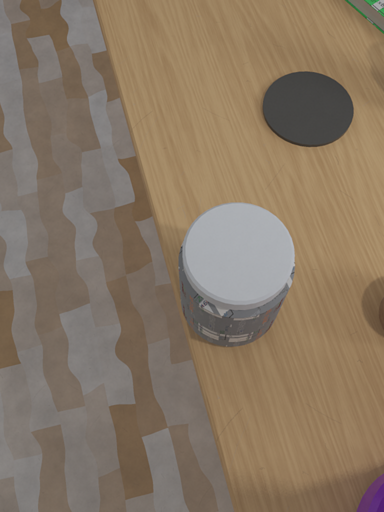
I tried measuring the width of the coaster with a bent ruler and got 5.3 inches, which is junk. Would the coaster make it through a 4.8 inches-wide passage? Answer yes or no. yes
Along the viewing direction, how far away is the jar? approximately 14 inches
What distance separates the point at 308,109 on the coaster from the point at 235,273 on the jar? approximately 9.6 inches
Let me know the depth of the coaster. approximately 20.8 inches
